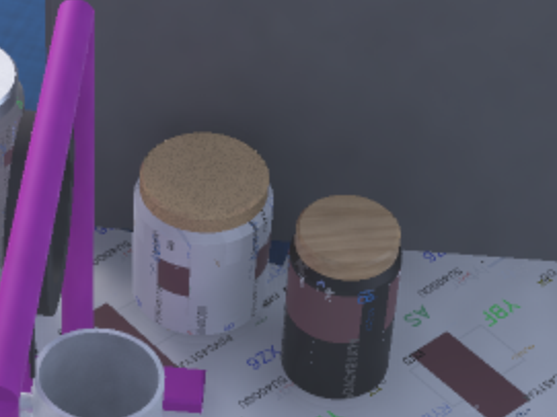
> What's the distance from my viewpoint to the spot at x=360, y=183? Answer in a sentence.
Along the camera's viewing axis, the spot at x=360, y=183 is 1.51 meters out.
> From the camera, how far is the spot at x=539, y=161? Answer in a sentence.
The camera sees the spot at x=539, y=161 at a depth of 1.49 meters.
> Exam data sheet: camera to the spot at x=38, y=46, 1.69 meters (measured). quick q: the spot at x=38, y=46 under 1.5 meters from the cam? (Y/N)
N
